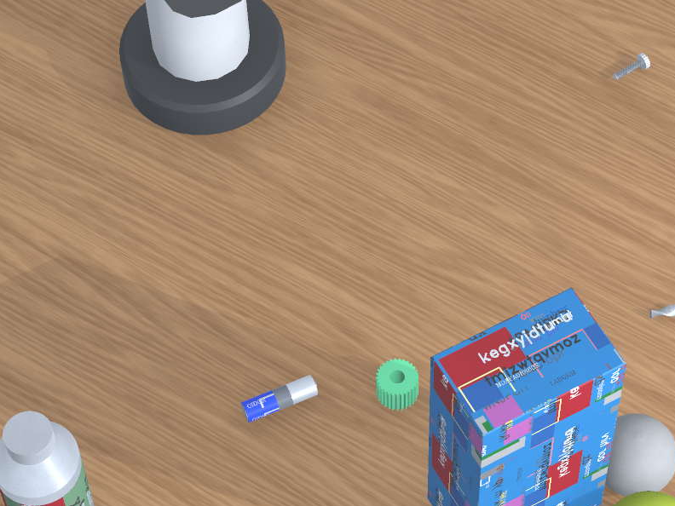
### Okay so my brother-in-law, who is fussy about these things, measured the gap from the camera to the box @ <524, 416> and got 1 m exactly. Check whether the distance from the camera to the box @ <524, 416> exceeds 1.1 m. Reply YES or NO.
NO

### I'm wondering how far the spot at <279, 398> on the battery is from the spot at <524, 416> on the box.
I get 0.2 m.

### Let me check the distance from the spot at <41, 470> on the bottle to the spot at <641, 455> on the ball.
I get 0.3 m.

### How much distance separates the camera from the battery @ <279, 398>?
1.2 m from the camera.

